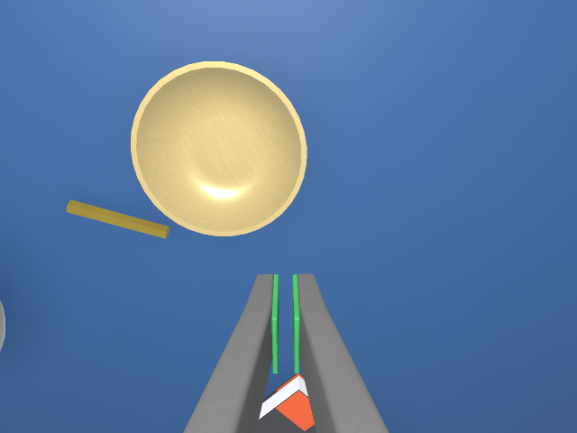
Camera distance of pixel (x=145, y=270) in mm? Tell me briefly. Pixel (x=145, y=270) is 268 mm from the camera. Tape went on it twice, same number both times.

Pixel (x=145, y=270) has a depth from the camera of 268 mm.

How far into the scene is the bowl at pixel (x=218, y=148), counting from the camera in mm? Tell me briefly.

The camera sees the bowl at pixel (x=218, y=148) at a depth of 235 mm.

